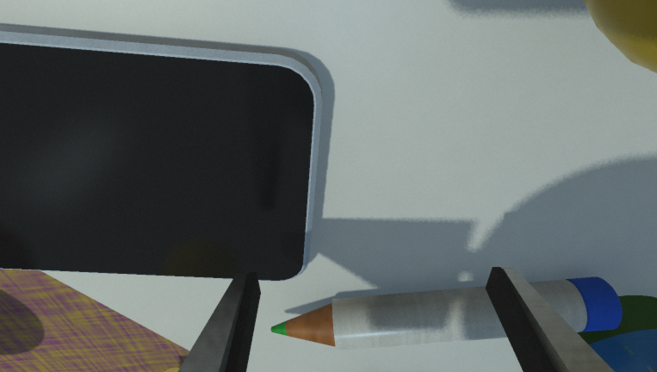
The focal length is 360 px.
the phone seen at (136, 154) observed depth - 3.7 inches
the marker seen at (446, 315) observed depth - 5 inches
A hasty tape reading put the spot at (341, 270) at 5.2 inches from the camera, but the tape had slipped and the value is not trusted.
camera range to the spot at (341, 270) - 5.3 inches
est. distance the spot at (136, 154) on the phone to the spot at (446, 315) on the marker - 4.4 inches
